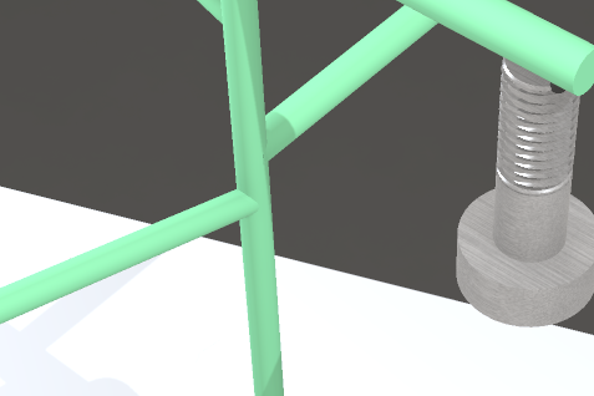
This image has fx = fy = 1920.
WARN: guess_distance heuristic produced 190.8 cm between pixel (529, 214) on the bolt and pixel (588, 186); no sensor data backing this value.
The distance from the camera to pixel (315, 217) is 192.1 cm.
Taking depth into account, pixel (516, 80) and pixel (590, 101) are 158.6 cm apart.
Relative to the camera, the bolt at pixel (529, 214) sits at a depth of 48.7 cm.
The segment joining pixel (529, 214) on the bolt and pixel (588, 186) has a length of 146.8 cm.
